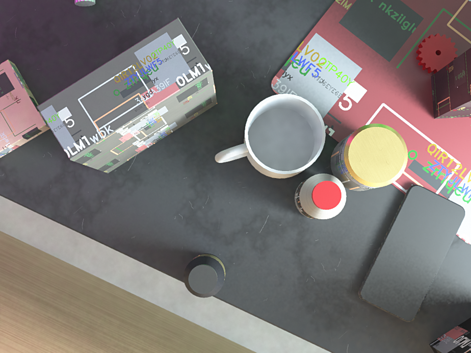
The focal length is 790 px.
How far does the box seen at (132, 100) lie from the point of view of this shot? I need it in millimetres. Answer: 718 mm
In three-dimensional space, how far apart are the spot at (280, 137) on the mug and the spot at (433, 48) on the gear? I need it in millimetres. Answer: 207 mm
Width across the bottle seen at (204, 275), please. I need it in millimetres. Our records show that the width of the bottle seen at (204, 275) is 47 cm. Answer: Roughly 47 mm. The 47 cm figure must have the wrong number or unit.
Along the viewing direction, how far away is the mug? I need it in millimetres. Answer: 926 mm
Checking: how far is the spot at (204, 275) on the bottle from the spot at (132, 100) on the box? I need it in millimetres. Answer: 210 mm
